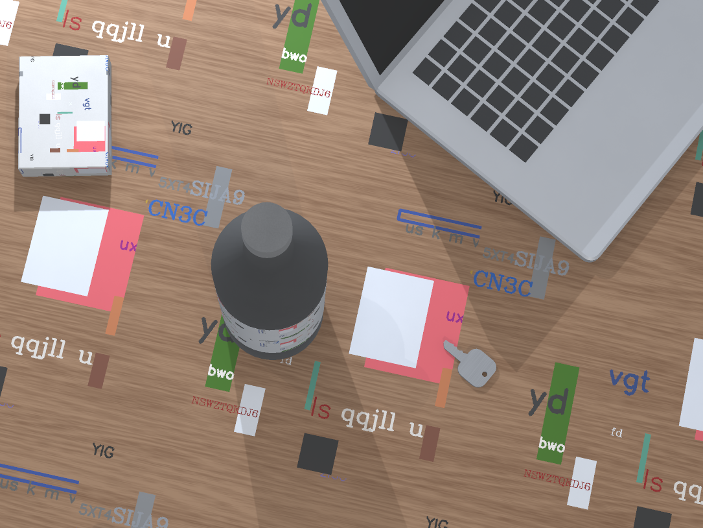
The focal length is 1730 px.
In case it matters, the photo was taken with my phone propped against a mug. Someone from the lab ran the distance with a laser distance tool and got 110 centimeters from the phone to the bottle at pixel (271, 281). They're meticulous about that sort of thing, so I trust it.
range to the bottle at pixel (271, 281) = 110 centimeters
